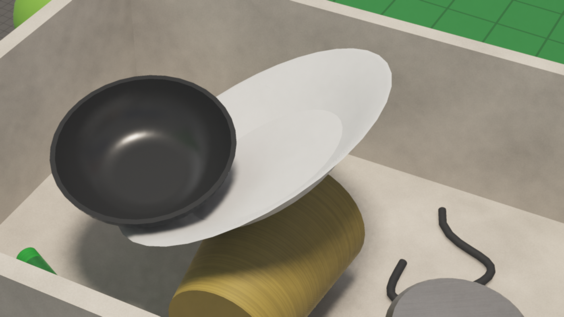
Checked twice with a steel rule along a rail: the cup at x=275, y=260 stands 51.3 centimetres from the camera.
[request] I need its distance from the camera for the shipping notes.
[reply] The depth is 51.3 centimetres.
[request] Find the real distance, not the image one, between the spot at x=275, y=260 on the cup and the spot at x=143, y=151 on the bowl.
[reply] Straight line: 11.5 centimetres.
